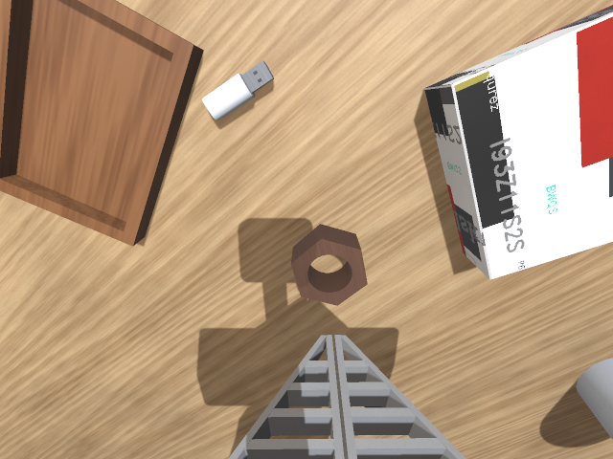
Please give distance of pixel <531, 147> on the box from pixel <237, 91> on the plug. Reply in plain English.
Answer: Between pixel <531, 147> on the box and pixel <237, 91> on the plug, the distance is 12.8 centimeters.
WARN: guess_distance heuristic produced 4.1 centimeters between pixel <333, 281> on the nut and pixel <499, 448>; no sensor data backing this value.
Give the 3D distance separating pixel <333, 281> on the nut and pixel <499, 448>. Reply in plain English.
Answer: The straight-line distance between pixel <333, 281> on the nut and pixel <499, 448> is 23.8 centimeters.
